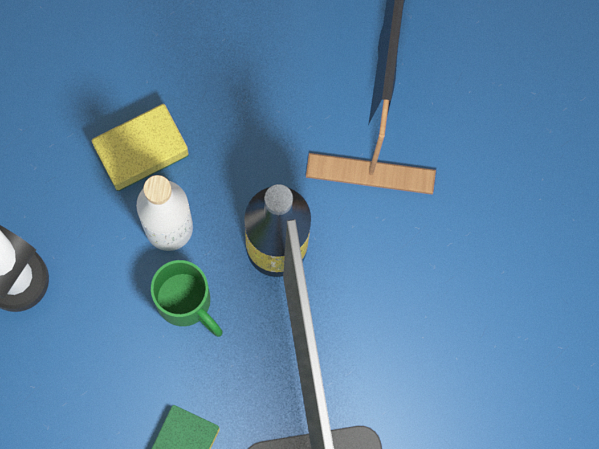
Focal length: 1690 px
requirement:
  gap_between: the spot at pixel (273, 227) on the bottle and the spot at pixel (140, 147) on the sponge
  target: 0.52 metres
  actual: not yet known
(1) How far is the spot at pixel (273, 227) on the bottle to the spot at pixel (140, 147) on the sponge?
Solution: My estimate is 0.28 metres.
